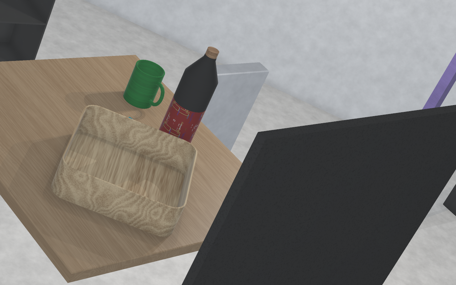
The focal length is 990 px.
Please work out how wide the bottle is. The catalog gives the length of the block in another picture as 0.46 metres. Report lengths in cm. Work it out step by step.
Depth ≈ 243.9 cm
Edges: (178, 84), (210, 99)
Size in pixels = √((210 - 178)² + (99 - 84)²) = 35 px
Real size = depth · size in pixels / focal length = 243.9 · 35 / 990 = 8.6 cm
